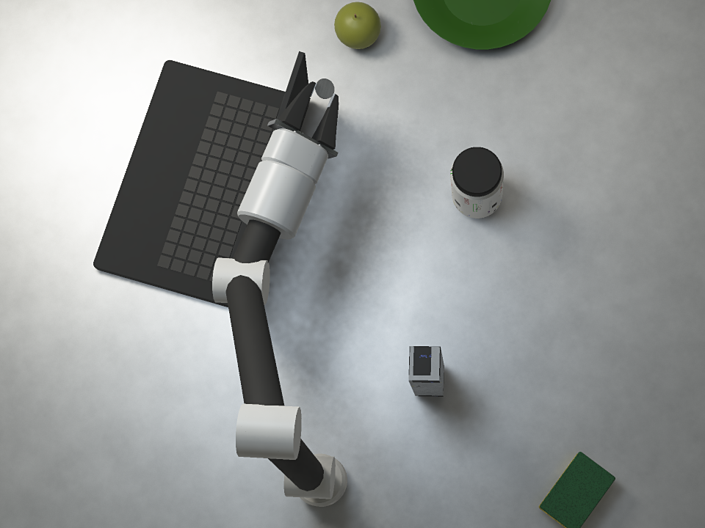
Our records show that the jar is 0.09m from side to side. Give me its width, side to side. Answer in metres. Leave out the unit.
0.09
